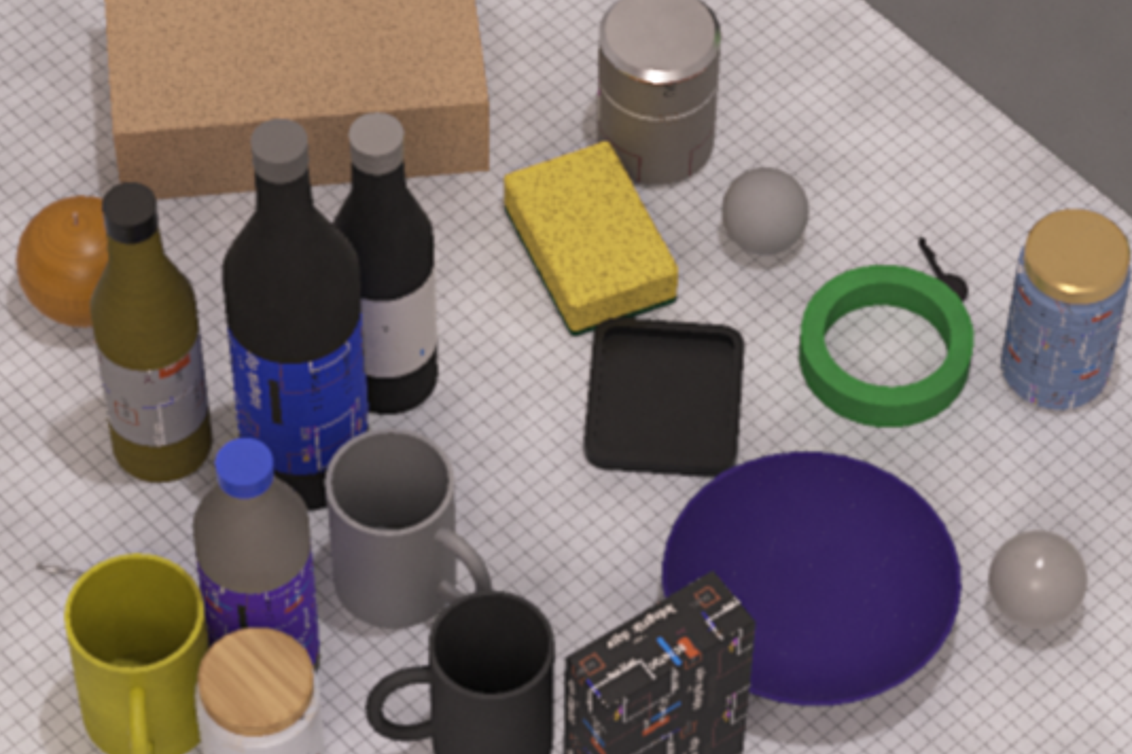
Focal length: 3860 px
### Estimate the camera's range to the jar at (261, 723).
Roughly 2.1 meters.

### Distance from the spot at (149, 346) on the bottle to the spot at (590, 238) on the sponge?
About 0.3 meters apart.

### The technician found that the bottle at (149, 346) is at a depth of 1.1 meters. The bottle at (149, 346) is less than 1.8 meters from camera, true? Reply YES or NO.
YES

